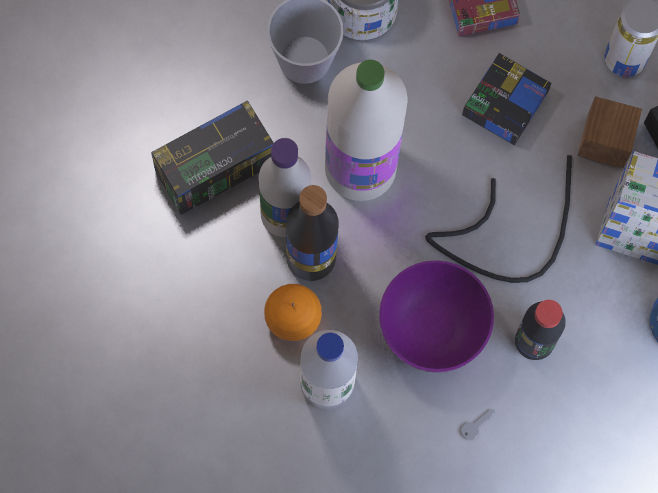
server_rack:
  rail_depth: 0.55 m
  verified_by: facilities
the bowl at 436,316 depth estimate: 2.3 m
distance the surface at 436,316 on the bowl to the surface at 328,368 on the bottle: 0.2 m
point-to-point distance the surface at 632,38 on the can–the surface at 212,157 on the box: 0.5 m
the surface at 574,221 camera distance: 2.3 m
